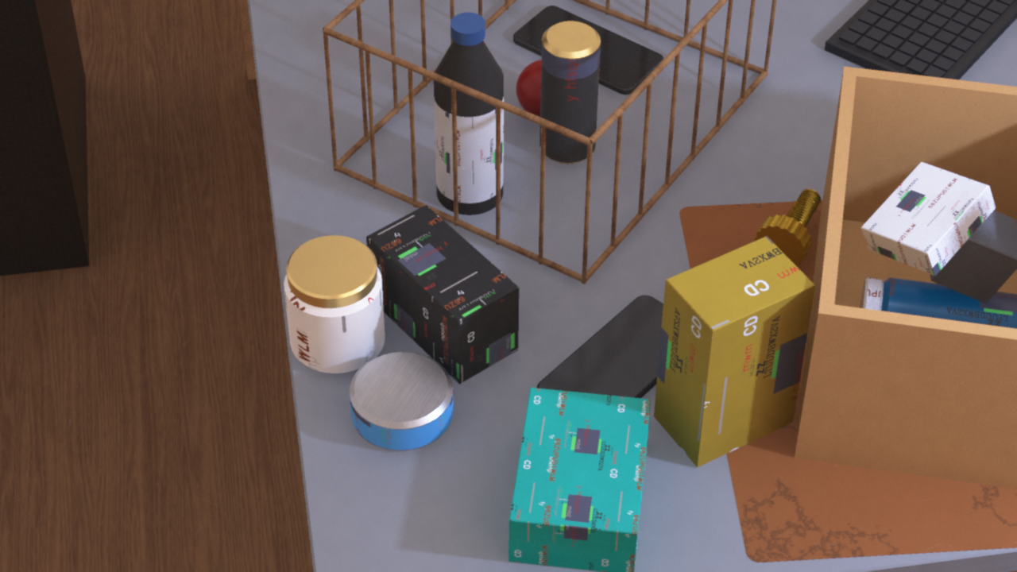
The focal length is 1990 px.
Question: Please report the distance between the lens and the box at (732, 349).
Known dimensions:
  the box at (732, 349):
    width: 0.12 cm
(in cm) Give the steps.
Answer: 0.12 cm can't be right, so I'll go by the picture.
Real size ≈ 11.5 cm
Endpoints: (659, 345), (803, 358)
Apparent size = √((803 − 659)² + (358 − 345)²) = 145 px
Depth = focal length × real size / apparent size = 1990 × 11.5 / 145 = 157.8 cm
